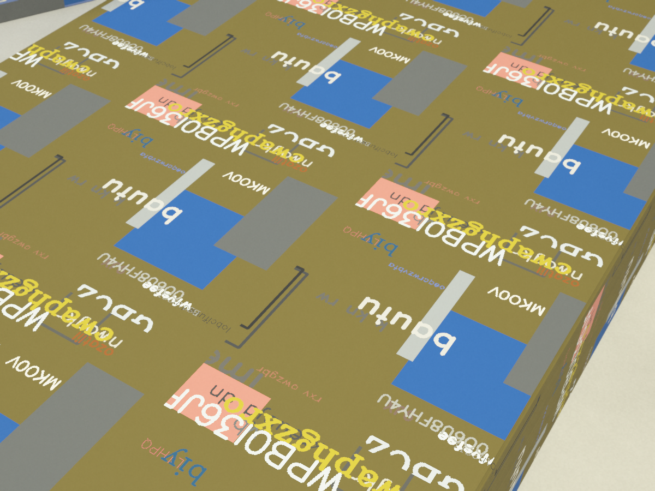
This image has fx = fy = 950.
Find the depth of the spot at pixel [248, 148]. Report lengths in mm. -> 259 millimetres.
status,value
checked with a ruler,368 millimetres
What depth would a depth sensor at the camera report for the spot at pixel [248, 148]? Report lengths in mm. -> 368 millimetres.
